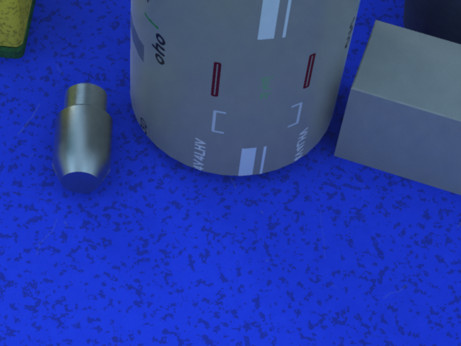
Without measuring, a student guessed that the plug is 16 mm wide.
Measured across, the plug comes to 20 mm.
